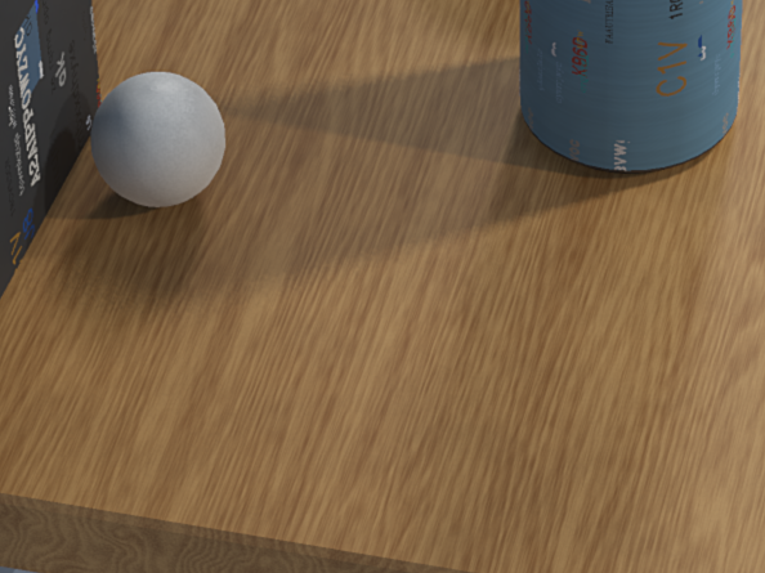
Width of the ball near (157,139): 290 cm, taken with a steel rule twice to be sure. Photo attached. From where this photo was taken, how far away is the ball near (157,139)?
Roughly 117.3 cm from the viewpoint.
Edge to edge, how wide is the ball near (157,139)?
That 290 cm doesn't fit this picture. I'd estimate 3.9 cm.
